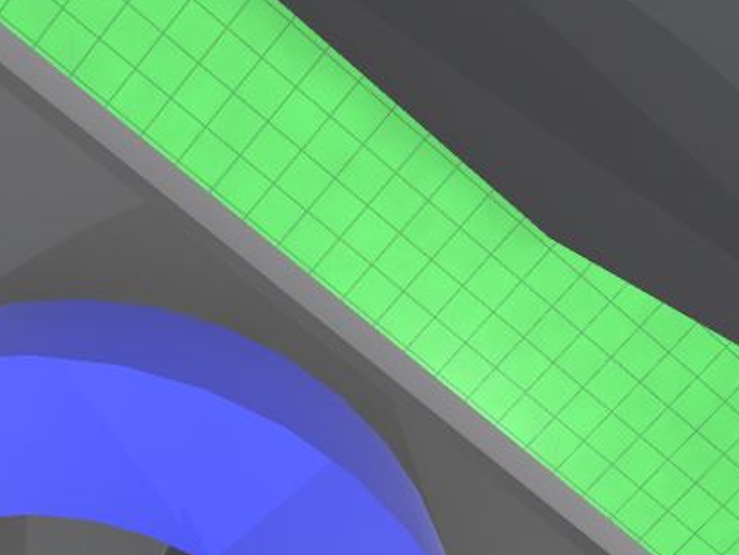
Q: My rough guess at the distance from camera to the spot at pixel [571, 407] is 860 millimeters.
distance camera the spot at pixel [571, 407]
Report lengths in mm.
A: 814 millimeters
